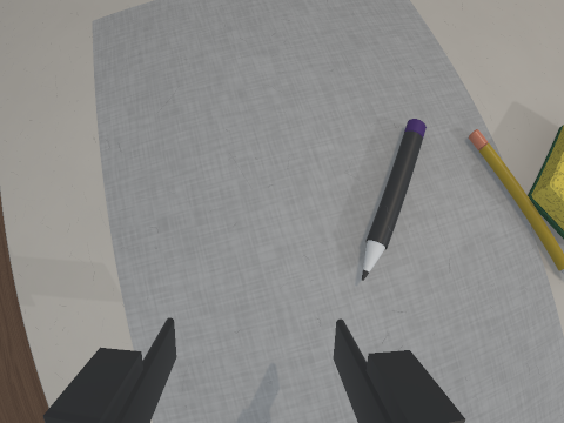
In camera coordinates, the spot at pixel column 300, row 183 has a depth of 23.6 cm.
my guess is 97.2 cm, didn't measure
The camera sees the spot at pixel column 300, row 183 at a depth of 23.6 cm.
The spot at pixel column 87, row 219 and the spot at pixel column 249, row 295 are 11.6 cm apart.
